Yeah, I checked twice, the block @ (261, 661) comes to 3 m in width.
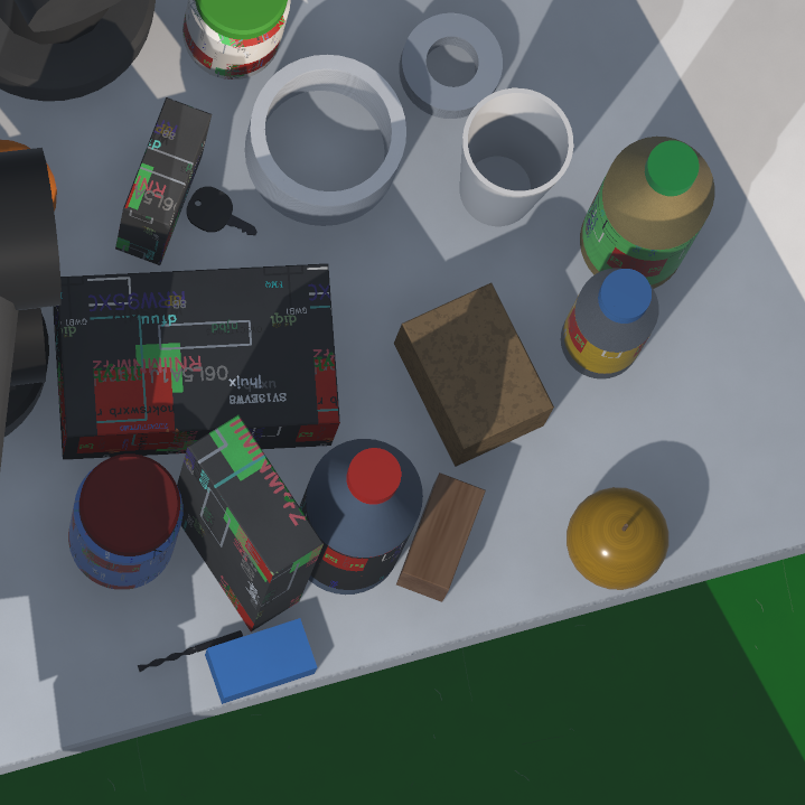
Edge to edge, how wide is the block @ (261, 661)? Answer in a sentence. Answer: 3 m can't be right. It looks like about 3 centimetres.
